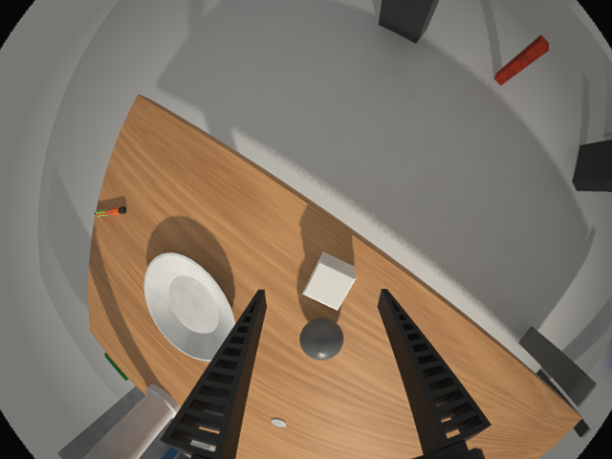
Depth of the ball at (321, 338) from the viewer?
18 cm.
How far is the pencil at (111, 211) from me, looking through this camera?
24 cm.
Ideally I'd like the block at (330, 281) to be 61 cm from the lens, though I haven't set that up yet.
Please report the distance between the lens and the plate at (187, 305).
24 cm.
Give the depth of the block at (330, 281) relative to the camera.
17 cm.
